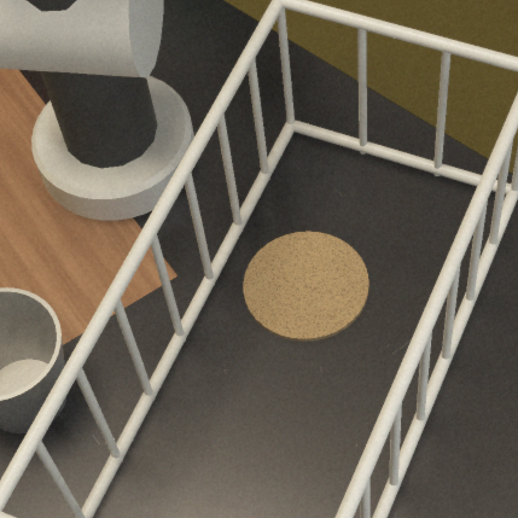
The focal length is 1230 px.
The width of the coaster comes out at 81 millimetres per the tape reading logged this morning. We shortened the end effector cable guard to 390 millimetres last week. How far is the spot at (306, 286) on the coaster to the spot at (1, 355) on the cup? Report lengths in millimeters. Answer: about 199 millimetres
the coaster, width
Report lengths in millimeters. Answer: 81 millimetres
